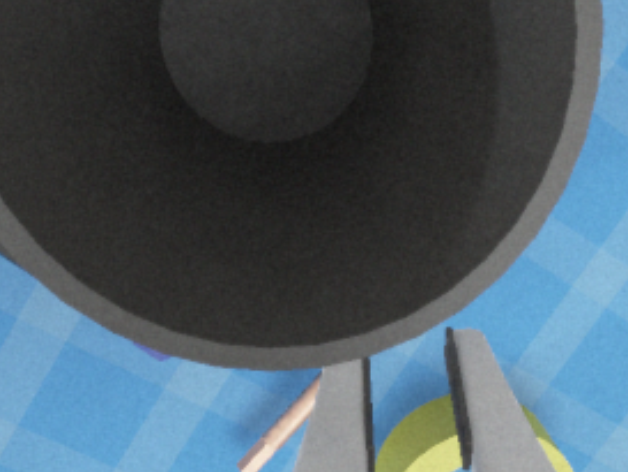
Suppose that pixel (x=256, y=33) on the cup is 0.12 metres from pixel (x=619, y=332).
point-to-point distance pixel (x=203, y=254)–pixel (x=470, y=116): 0.04 metres.
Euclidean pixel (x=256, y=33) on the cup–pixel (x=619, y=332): 0.12 metres.
